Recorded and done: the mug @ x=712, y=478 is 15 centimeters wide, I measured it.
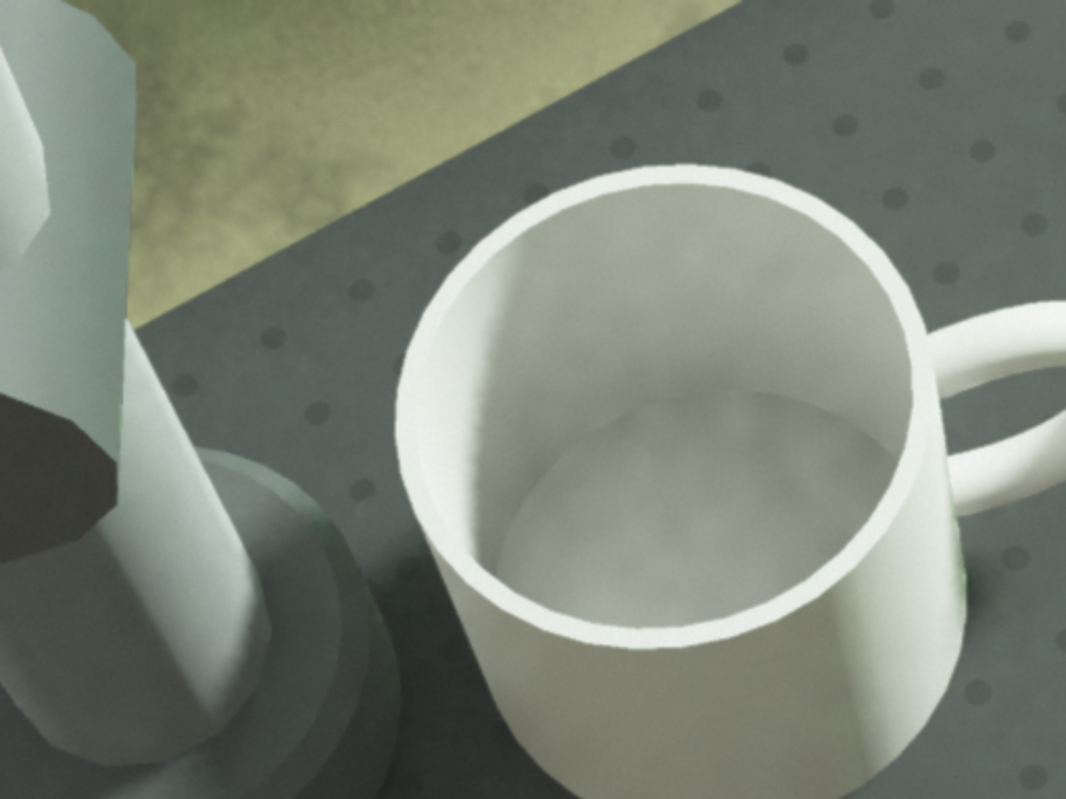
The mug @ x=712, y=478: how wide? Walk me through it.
Real size ≈ 15.0 cm (your figure)
No estimate is needed, so the answer is 15.0 cm.
